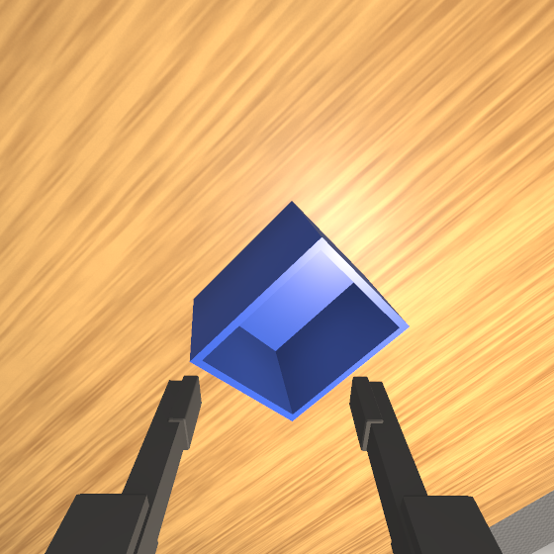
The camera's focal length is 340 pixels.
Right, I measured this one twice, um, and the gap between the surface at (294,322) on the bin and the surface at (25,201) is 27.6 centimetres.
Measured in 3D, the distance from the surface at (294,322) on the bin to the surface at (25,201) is 27.6 centimetres.
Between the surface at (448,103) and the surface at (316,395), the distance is 29.3 centimetres.
